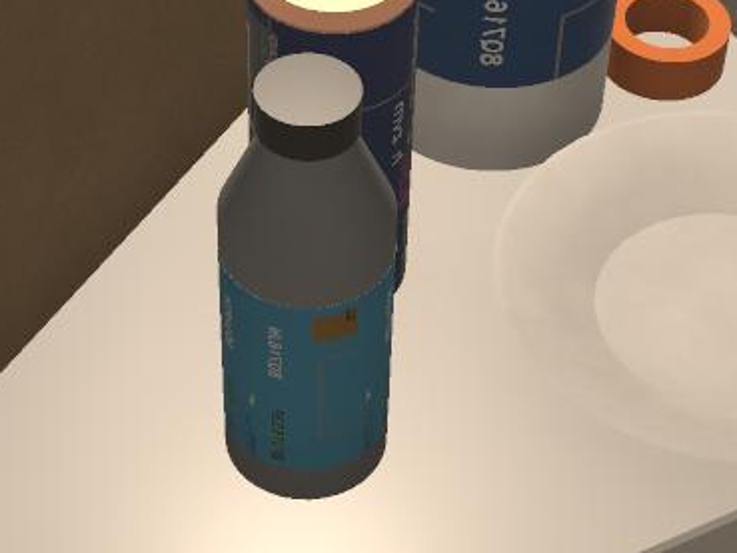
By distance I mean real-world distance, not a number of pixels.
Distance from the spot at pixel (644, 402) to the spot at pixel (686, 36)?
approximately 0.196 metres
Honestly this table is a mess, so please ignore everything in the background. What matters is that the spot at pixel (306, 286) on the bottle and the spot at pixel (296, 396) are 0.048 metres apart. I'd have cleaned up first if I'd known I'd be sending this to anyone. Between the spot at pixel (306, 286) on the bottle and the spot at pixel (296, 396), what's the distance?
0.048 metres
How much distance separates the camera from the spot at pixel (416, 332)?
approximately 0.753 metres
